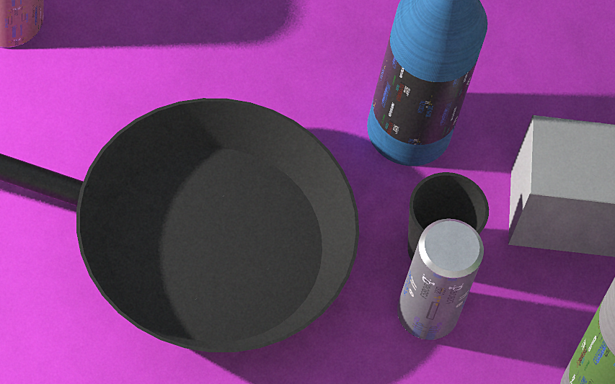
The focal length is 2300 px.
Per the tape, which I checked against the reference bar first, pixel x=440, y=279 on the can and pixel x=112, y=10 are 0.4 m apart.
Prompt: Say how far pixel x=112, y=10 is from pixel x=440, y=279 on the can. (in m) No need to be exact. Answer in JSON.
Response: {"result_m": 0.4}

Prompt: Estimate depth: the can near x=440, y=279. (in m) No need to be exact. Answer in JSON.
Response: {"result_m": 1.7}

